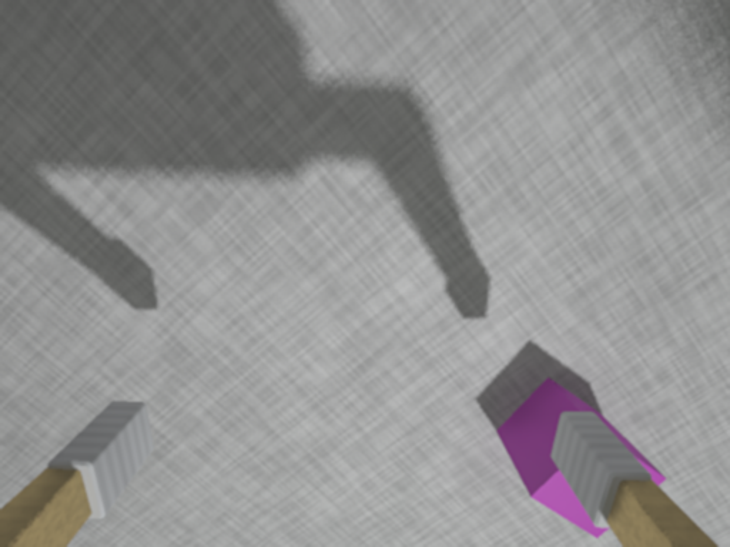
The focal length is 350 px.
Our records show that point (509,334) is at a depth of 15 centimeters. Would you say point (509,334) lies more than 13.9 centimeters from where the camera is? yes
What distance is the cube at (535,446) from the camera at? 14 centimeters
